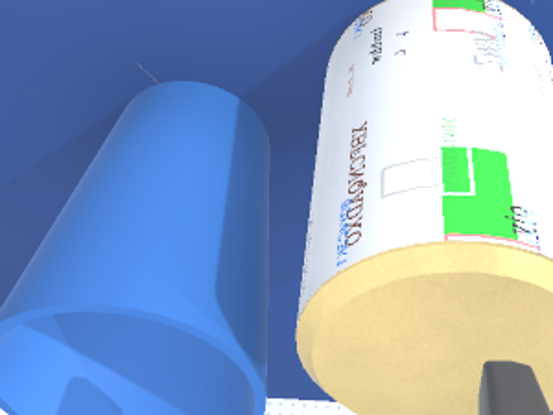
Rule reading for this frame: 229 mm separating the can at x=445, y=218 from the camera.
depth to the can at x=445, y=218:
229 mm.
